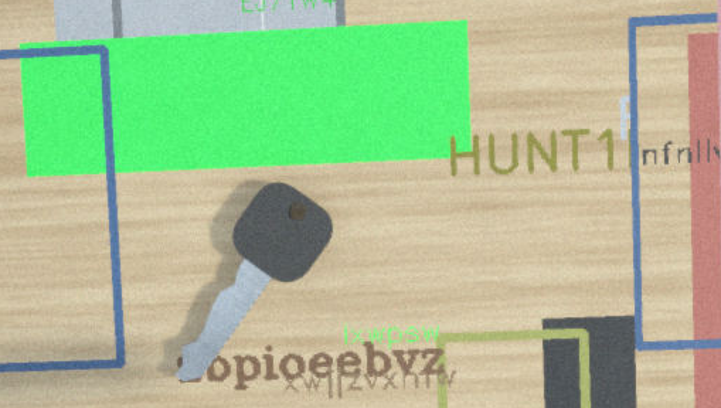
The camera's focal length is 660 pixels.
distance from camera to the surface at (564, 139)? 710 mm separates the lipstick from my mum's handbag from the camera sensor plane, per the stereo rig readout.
~144 mm
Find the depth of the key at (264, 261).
~139 mm
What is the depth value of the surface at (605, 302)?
~143 mm
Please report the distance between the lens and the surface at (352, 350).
~142 mm
